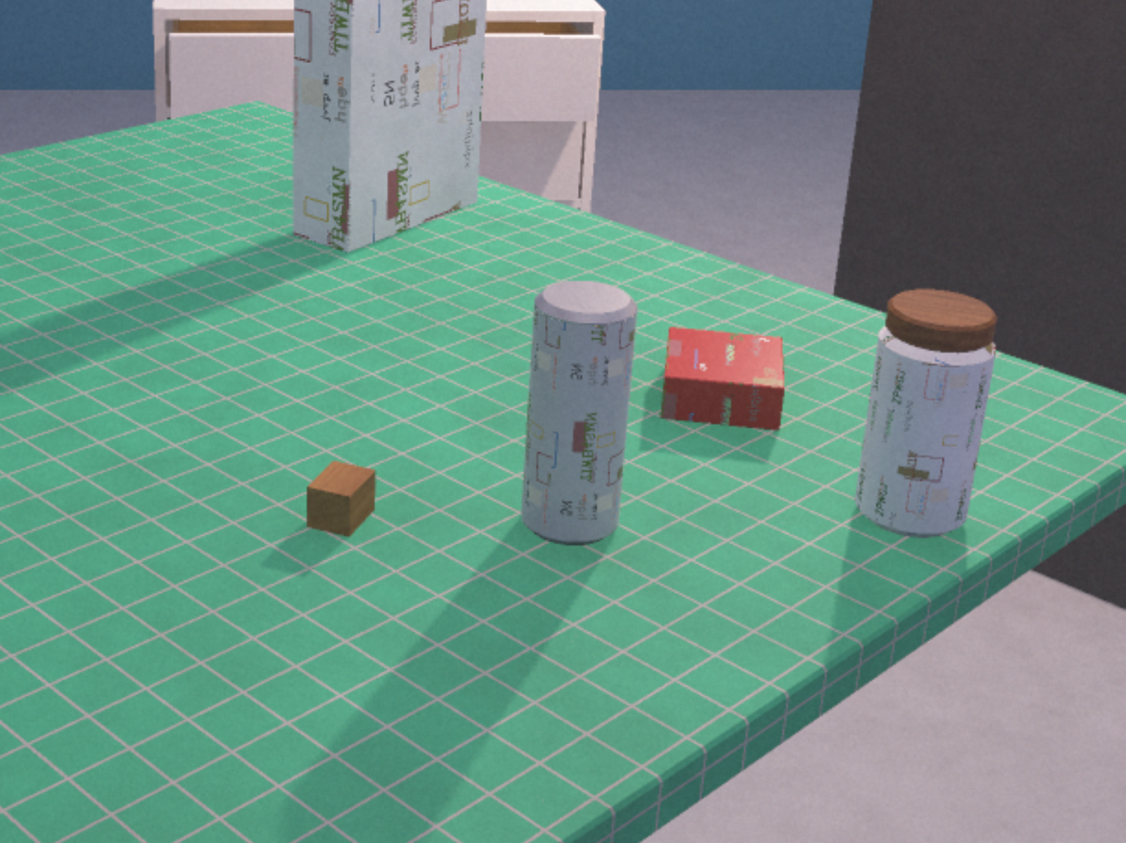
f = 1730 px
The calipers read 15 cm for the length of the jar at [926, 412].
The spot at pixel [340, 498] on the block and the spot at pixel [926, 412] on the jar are 34.9 cm apart.
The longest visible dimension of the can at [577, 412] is 15.7 cm.
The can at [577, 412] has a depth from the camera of 99.8 cm.
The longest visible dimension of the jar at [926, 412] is 15 cm.
